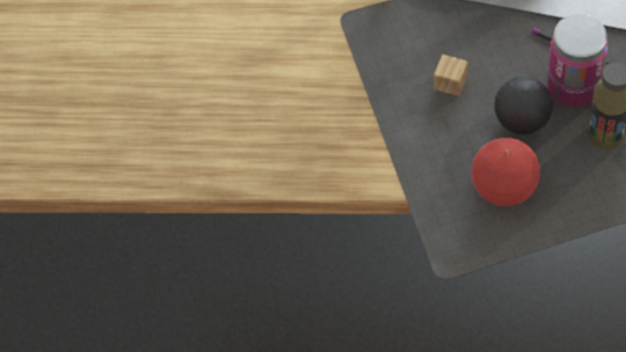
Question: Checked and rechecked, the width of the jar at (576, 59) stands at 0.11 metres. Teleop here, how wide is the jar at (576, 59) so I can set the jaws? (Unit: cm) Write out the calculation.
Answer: True span ≈ 11.0 cm (given)
There's nothing to calculate: the width is 11.0 cm.
